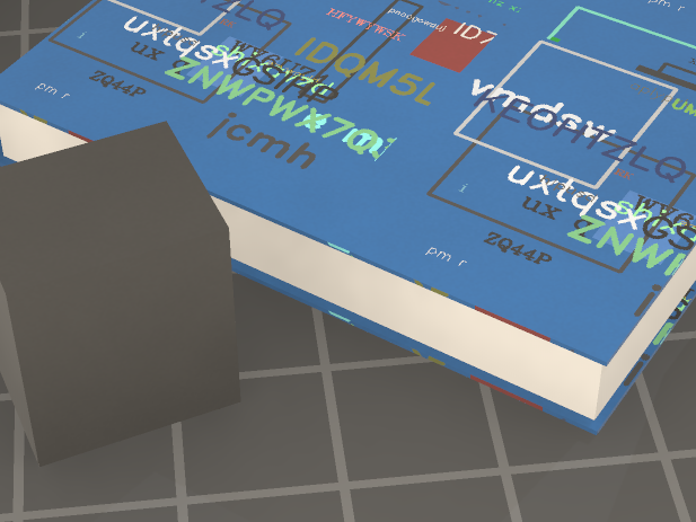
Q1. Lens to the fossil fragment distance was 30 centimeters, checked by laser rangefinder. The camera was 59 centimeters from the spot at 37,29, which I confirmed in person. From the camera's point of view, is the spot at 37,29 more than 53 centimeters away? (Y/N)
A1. Y

